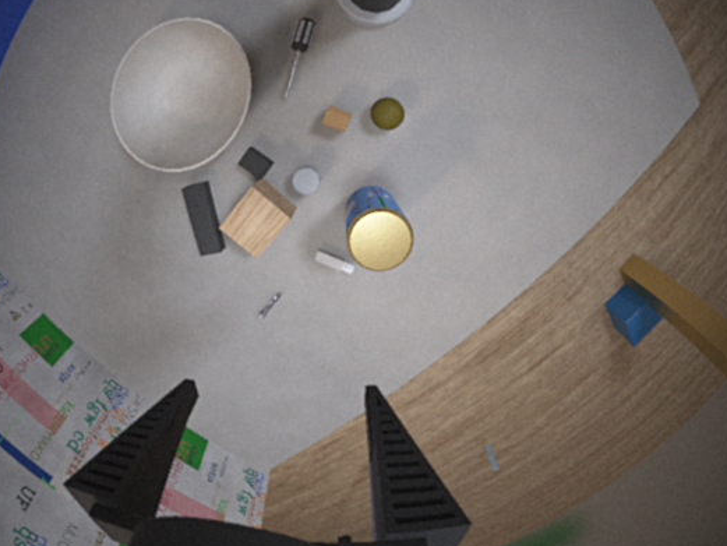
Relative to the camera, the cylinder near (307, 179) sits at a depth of 0.39 metres.
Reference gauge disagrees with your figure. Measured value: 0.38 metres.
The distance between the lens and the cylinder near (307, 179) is 0.38 metres.
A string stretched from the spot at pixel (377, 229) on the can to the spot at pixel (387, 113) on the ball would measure 0.14 metres.
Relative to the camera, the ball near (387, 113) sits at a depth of 0.35 metres.
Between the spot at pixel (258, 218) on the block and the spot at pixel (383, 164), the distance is 0.16 metres.
